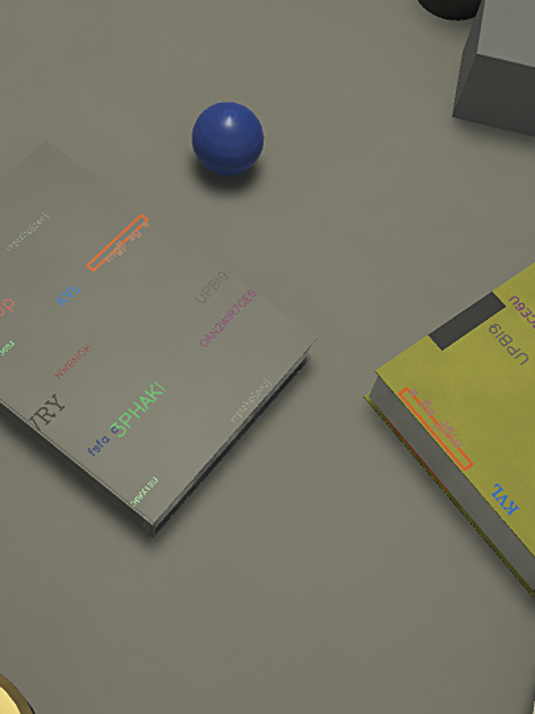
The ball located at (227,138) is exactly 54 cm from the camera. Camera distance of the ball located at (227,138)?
54 cm.
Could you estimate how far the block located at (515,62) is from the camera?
56 cm.
